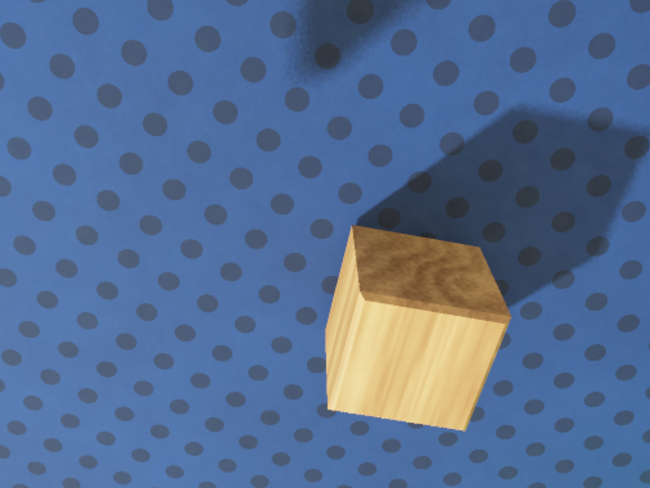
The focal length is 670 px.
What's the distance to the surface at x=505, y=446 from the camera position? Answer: 17.7 cm
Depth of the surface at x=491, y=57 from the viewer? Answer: 12.8 cm
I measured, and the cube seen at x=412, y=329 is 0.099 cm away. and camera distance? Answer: Roughly 12.4 cm. The 0.099 cm figure must have the wrong number or unit.
